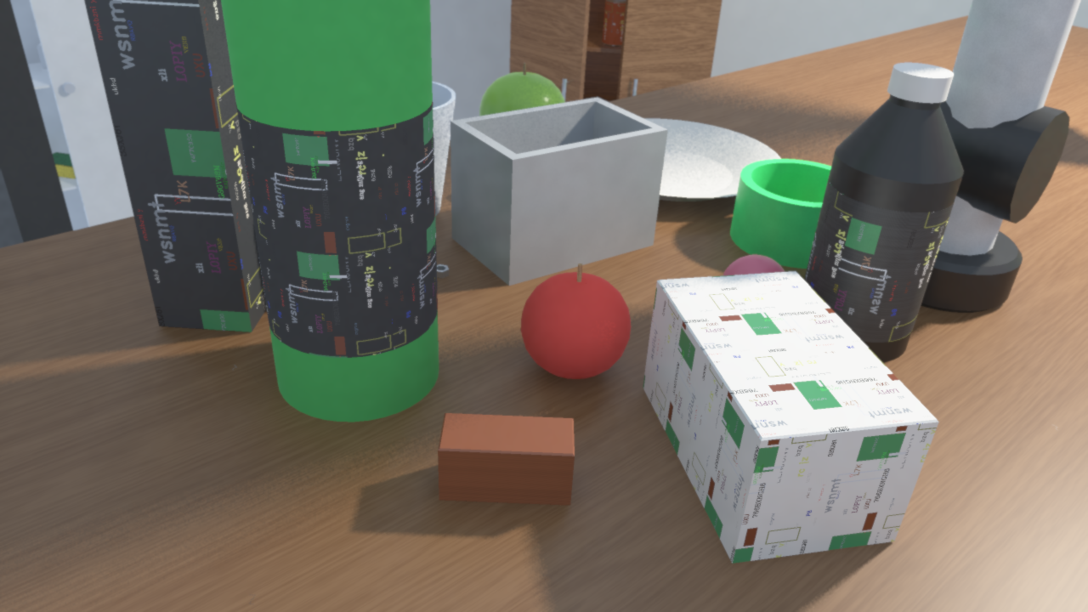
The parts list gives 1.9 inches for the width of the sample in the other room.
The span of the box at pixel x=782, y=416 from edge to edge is 4.7 inches.
